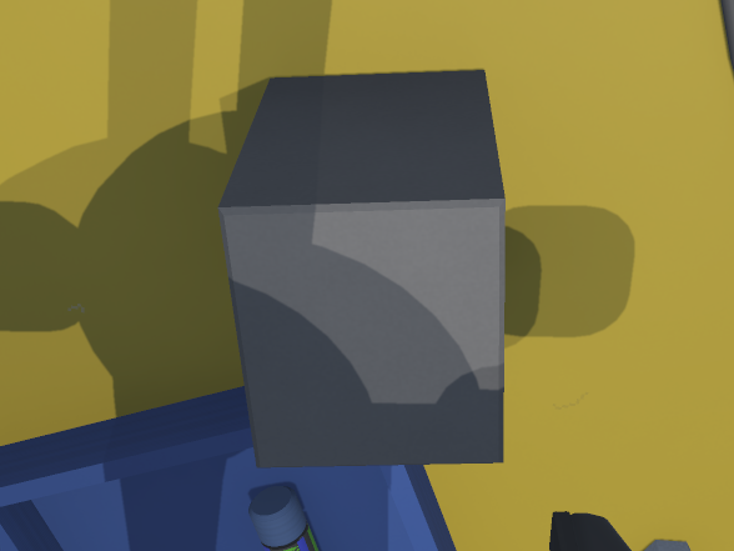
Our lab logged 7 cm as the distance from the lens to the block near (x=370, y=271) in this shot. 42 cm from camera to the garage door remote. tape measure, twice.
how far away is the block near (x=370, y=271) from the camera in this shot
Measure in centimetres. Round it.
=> Measured from the camera, the block near (x=370, y=271) is 7 cm away.
